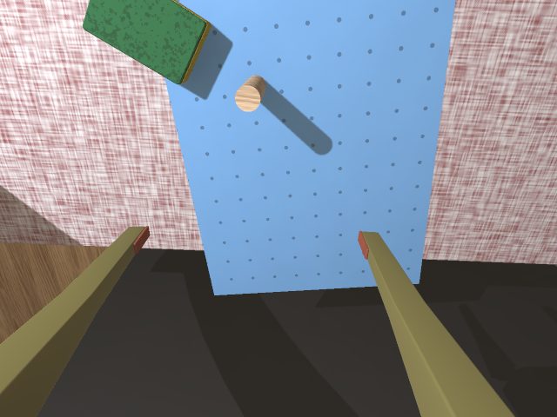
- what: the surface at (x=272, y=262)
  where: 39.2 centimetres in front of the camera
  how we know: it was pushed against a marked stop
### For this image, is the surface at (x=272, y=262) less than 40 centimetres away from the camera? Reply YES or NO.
YES

